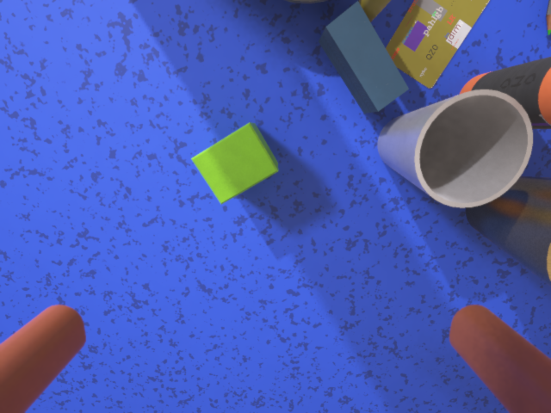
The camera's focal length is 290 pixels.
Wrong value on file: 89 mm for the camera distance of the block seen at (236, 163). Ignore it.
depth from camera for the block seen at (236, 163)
216 mm
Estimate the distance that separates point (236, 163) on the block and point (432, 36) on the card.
199 mm
